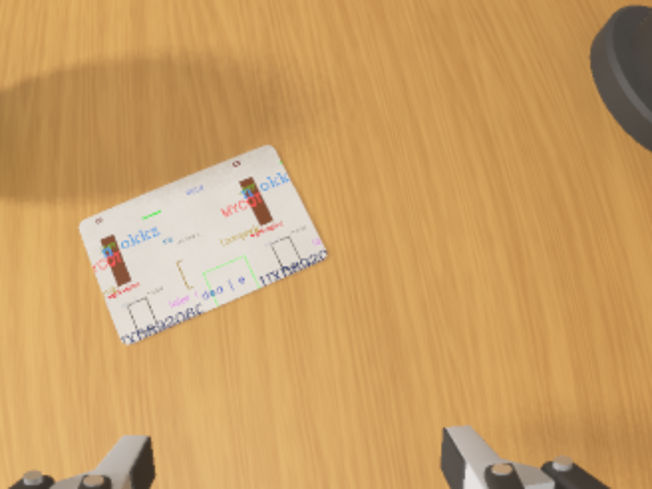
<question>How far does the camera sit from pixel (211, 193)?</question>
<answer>Approximately 0.229 meters.</answer>
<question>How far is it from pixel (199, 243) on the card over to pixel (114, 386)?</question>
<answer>Approximately 0.064 meters.</answer>
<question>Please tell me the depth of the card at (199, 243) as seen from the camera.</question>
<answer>Approximately 0.222 meters.</answer>
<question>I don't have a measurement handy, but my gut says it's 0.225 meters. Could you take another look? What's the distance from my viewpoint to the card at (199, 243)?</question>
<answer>Approximately 0.222 meters.</answer>
